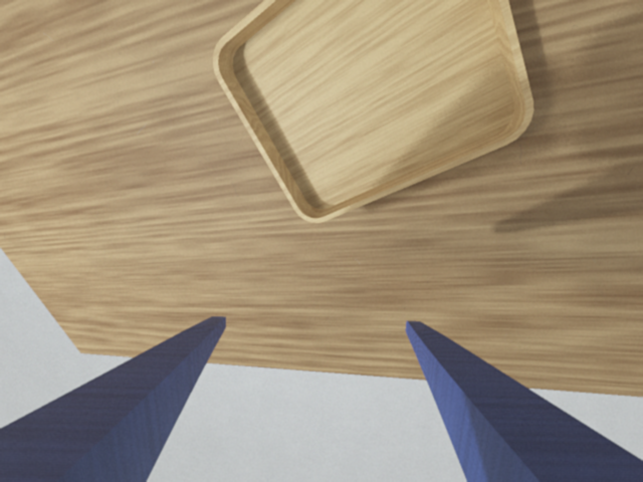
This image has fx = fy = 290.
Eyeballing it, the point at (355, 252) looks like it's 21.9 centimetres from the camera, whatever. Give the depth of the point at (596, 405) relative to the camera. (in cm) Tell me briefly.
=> I'd estimate 112.6 centimetres.
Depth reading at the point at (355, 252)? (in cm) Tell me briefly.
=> Roughly 21.6 centimetres from the viewpoint.
